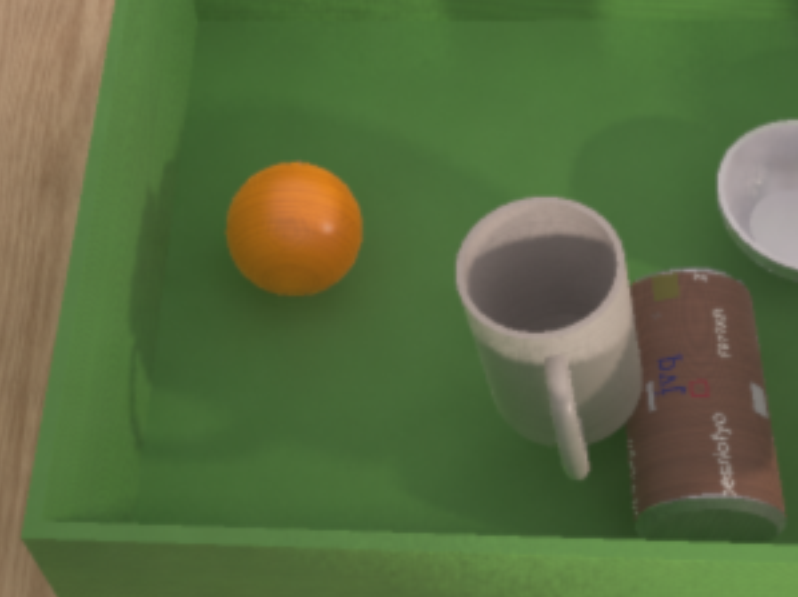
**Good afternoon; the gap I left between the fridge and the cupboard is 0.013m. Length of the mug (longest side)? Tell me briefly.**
0.117m or so.

